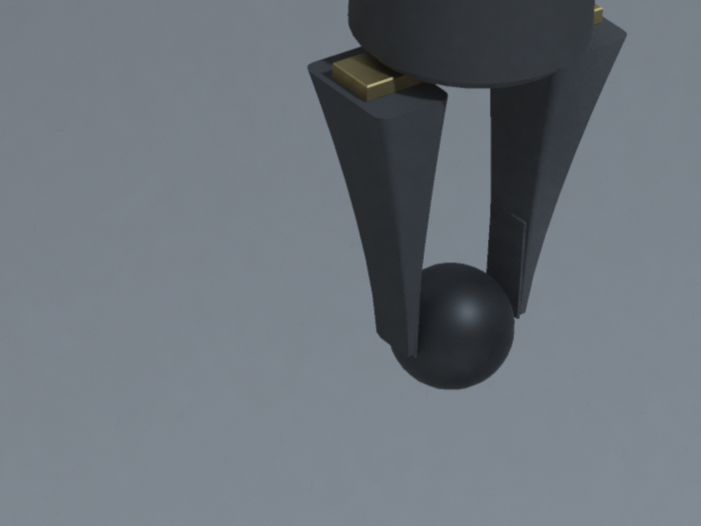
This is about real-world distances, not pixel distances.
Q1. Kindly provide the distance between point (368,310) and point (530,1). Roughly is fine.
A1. Going straight from point (368,310) to point (530,1) covers 219 cm.

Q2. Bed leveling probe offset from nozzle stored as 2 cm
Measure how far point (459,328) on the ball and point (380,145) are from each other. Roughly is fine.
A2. Straight-line distance, point (459,328) on the ball to point (380,145): 9 cm.

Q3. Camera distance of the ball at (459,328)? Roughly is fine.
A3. The depth of the ball at (459,328) is 166 cm.

